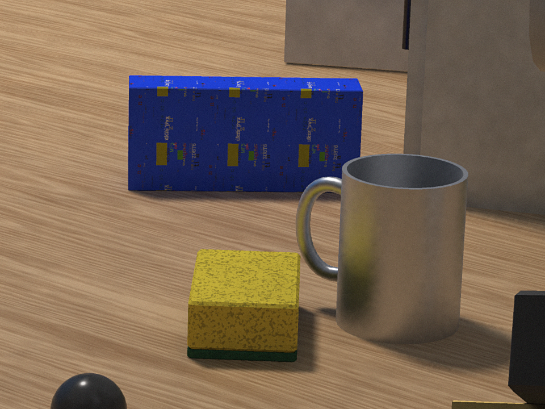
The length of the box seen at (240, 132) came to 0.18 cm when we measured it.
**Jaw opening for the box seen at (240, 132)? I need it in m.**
0.09m

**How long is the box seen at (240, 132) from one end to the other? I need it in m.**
I think there's been a mix-up: it looks like 0.18m, not 0.18 cm.

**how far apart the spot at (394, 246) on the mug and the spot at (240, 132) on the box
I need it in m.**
0.34m

